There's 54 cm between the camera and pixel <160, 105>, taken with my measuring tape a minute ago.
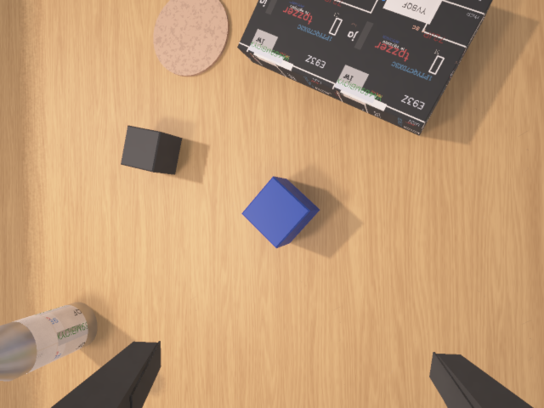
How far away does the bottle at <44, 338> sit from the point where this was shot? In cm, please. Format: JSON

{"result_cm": 49.4}

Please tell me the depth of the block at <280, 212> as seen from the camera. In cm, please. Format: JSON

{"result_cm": 42.3}

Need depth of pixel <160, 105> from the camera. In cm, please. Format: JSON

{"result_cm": 54}

